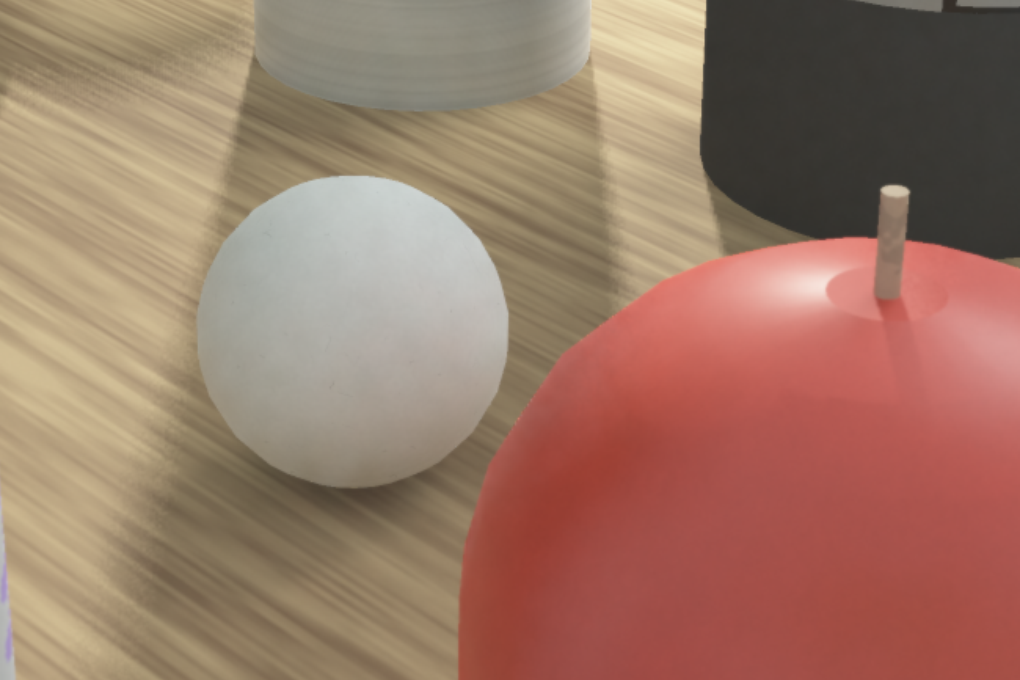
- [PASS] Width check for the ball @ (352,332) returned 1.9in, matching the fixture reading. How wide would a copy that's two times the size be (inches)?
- 3.8in
